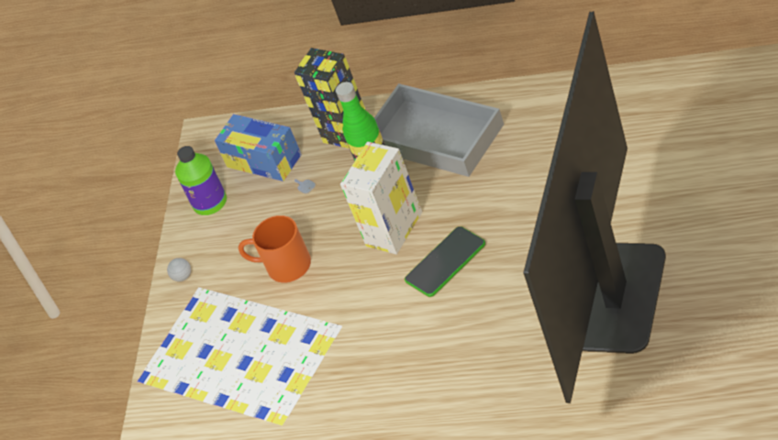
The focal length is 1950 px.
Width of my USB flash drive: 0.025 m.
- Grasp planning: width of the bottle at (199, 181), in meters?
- 0.06 m.
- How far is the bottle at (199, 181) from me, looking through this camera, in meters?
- 3.46 m.
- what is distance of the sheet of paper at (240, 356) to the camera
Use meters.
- 3.28 m.
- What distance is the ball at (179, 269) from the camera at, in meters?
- 3.4 m.
